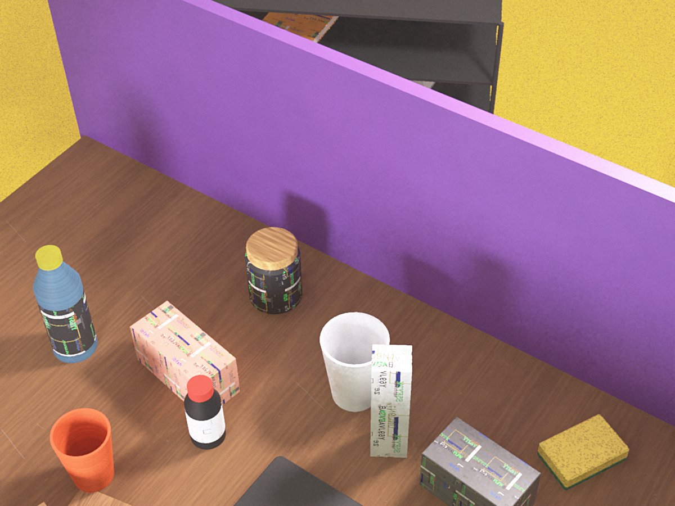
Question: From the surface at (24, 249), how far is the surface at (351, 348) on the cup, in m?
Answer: Approximately 0.52 m.

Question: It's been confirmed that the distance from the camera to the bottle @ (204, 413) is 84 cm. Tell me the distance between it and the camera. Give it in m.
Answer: 0.84 m.

